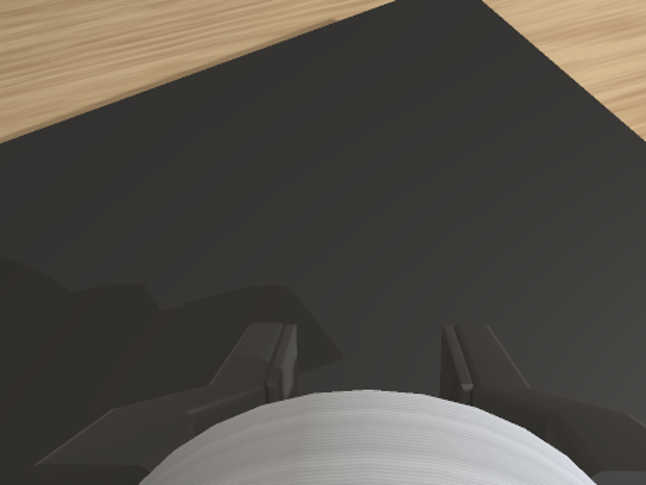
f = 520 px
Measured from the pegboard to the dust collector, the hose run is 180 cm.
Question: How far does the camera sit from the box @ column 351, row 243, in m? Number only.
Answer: 0.155

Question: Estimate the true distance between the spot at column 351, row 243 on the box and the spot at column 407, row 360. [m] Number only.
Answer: 0.039

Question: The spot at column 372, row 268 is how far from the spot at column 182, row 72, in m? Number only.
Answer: 0.189

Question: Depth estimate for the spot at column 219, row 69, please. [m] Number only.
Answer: 0.205

